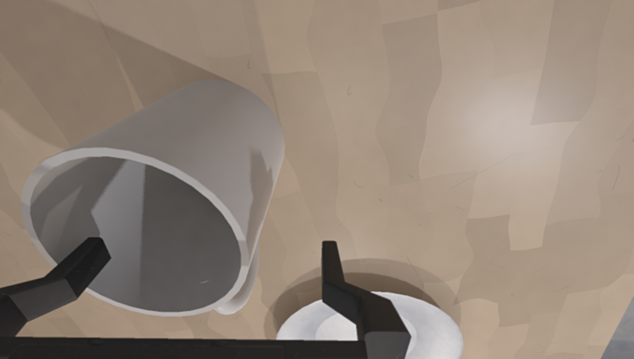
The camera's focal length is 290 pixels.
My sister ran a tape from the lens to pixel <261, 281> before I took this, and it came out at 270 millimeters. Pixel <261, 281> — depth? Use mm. 270 millimeters
